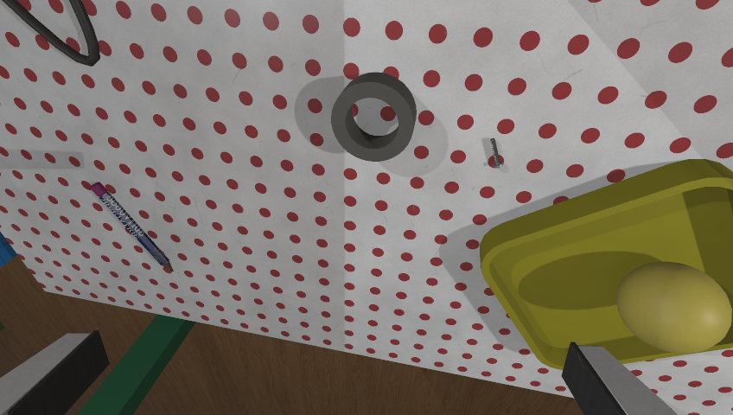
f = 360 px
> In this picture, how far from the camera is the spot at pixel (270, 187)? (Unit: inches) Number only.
11.1
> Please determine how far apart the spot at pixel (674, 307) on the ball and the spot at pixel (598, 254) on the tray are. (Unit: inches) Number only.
2.1
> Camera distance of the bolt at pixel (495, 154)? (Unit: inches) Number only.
8.9
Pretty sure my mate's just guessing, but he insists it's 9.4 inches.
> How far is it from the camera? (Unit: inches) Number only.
8.9
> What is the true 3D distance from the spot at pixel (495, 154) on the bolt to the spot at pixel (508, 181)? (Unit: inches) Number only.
1
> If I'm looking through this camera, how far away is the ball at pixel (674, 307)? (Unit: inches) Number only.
8.3
